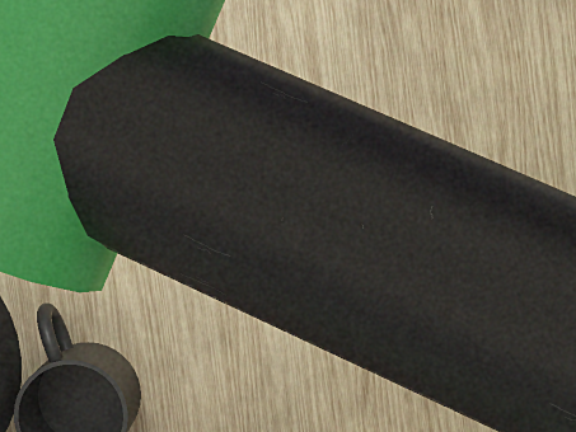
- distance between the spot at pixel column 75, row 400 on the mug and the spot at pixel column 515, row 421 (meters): 0.723
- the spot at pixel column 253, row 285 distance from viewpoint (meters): 0.473
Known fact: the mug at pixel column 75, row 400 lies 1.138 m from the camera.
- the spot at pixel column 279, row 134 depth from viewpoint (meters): 0.465
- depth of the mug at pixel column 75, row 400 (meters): 1.138
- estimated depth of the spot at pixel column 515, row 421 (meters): 0.456
